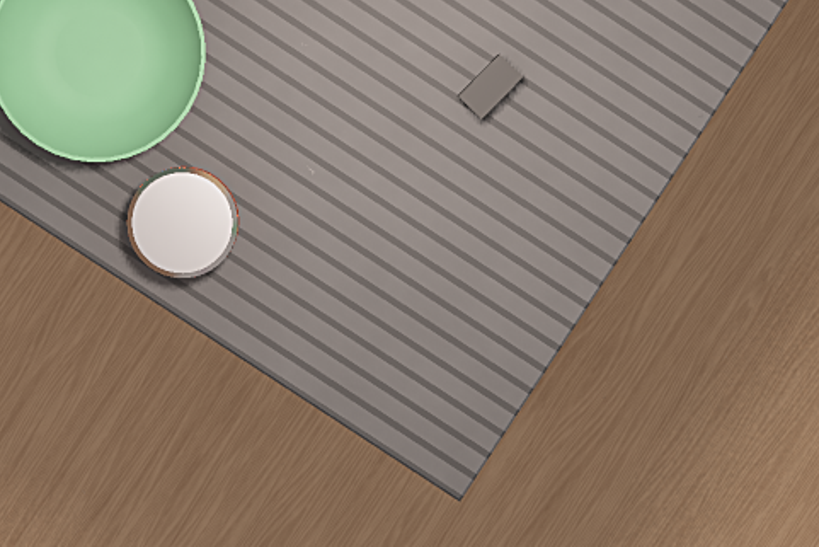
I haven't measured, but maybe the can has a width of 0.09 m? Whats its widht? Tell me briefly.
About 0.08 m across.
